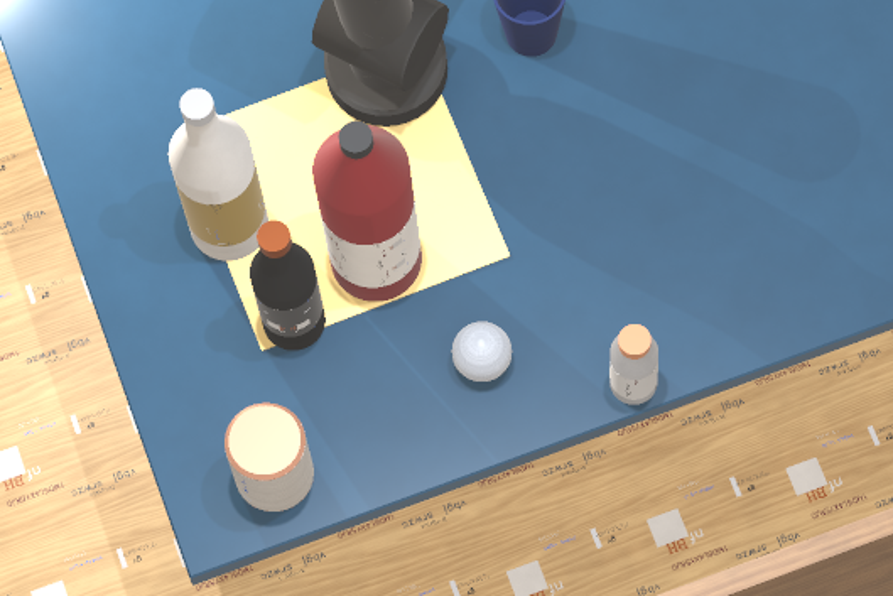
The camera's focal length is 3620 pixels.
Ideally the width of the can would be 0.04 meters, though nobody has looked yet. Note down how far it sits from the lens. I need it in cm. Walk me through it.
Actual size: about 7.2 cm
Endpoints: (231, 469), (306, 444)
Size in pixels = sqrt((306 - 231)^2 + (469 - 444)^2) = 79 px
Depth = focal length * actual size / size in pixels = 3620 * 7.2 / 79 = 329.9 cm
